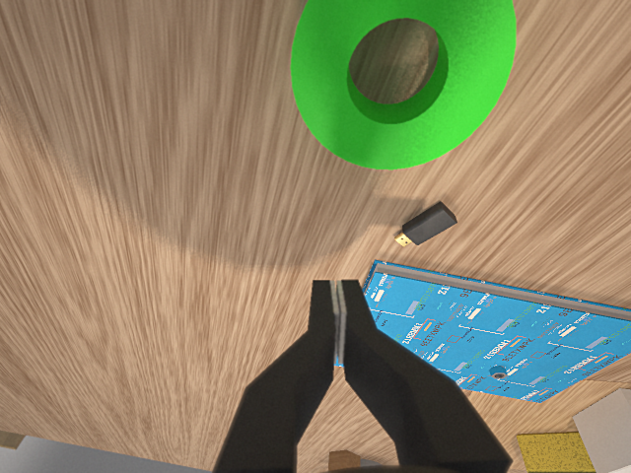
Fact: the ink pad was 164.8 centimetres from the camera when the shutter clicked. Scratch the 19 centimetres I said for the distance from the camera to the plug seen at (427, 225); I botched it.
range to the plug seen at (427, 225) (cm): 16
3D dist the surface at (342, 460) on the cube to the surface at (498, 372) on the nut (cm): 32.5
